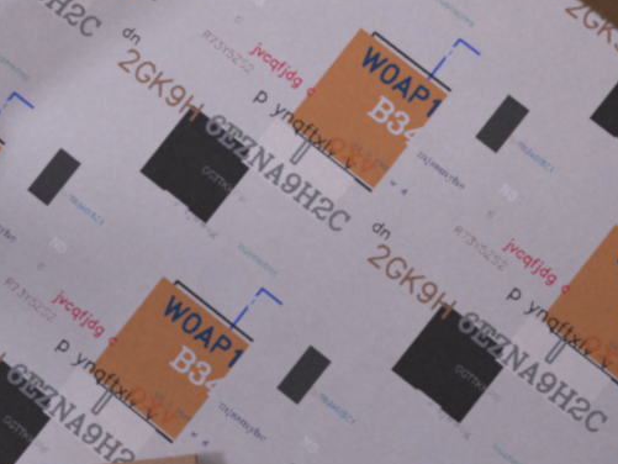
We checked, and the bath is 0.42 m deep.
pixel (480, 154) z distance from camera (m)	1.22
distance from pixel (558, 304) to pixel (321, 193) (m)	0.15
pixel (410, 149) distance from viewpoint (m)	1.22
